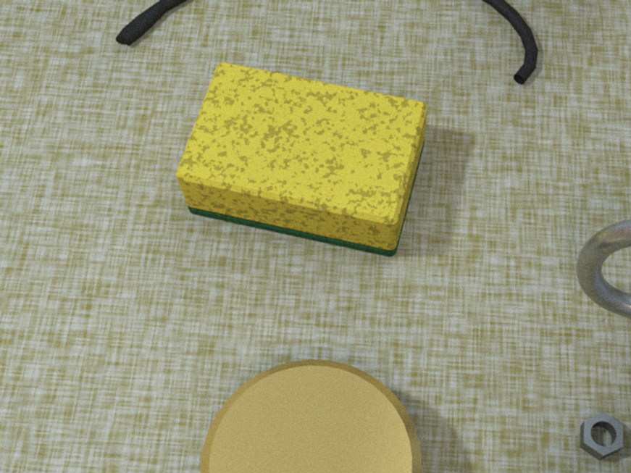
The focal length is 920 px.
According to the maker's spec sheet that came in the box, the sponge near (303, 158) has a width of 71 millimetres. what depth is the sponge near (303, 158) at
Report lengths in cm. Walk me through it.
True size ≈ 7.1 cm (your figure)
Edges: (283, 233), (317, 81)
Size in pixels = √((317 - 283)² + (233 - 81)²) = 156 px
Depth = focal length × true size / size in pixels = 920 × 7.1 / 156 = 41.9 cm
